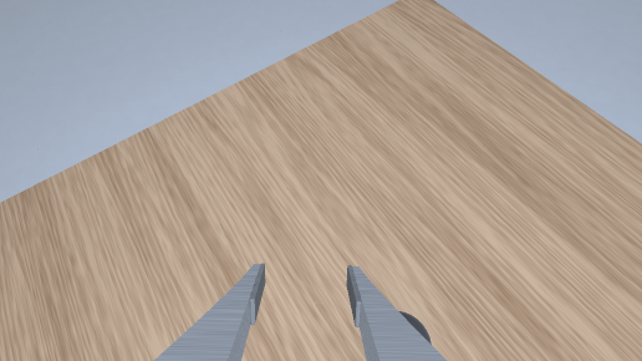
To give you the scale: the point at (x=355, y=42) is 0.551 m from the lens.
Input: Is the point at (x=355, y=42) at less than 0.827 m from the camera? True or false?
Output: True.
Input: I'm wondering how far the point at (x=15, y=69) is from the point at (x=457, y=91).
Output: Approximately 3.079 m.
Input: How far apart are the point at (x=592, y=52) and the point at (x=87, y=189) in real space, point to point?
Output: Approximately 2.816 m.
